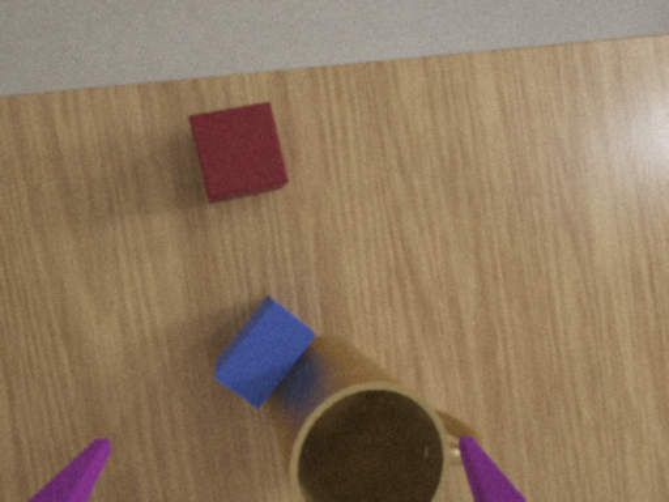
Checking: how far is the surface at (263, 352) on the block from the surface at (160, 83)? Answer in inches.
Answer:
6.5 inches.
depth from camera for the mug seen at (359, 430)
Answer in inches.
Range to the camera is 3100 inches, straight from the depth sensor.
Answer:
That 3100 inches doesn't fit this picture. I'd estimate 12.4 inches.
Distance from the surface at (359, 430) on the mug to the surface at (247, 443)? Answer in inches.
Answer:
2.7 inches.
